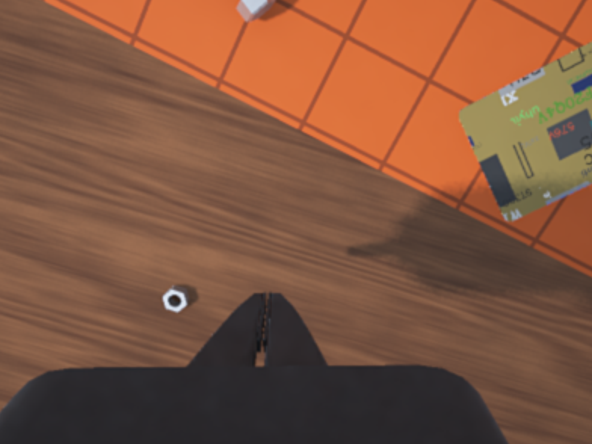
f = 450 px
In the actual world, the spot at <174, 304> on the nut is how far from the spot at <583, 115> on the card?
~192 millimetres.
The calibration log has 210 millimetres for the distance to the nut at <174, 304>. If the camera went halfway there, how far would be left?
105 millimetres.
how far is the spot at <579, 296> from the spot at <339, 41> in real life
~156 millimetres.
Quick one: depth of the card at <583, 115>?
~182 millimetres.
